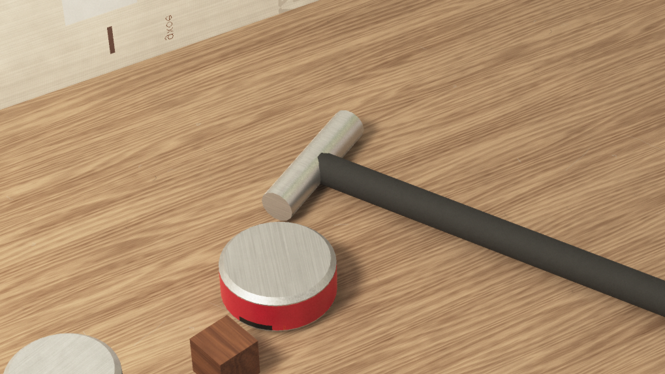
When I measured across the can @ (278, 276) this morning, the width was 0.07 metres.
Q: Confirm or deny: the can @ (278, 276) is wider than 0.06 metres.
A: Yes.
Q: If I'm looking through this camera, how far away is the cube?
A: 1.05 metres.
